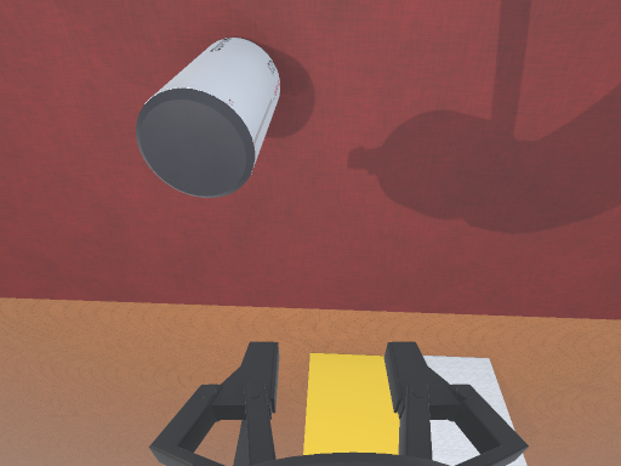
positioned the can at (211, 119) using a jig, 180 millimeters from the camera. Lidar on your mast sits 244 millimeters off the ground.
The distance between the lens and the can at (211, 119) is 180 millimeters.
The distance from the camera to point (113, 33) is 268 millimeters.
